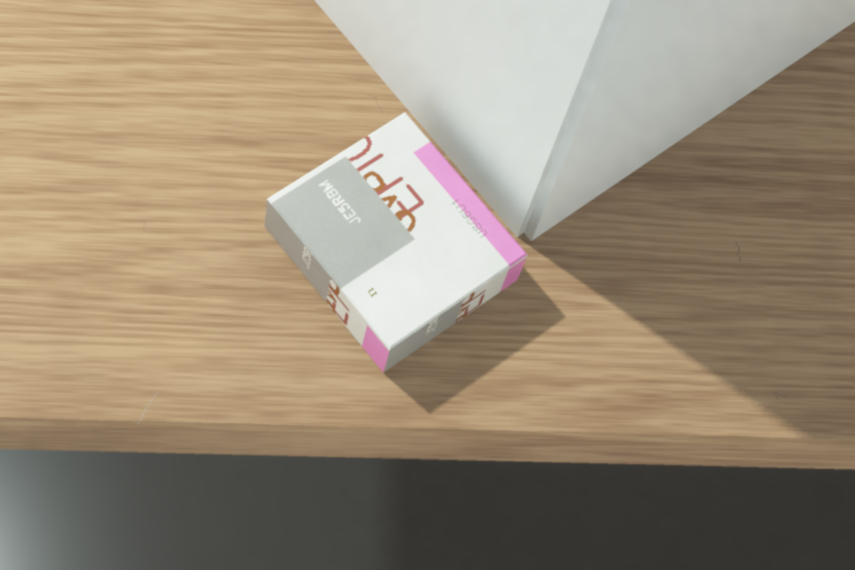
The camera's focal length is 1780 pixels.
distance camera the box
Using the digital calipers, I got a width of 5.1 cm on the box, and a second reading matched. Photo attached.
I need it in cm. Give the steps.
Actual span = 5.1 cm (your figure)
Edges: (321, 296), (463, 181)
Span in pixels = √((463 - 321)² + (296 - 181)²) = 183 px
Distance from the camera = focal length · actual span / span in pixels = 1780 · 5.1 / 183 = 49.6 cm
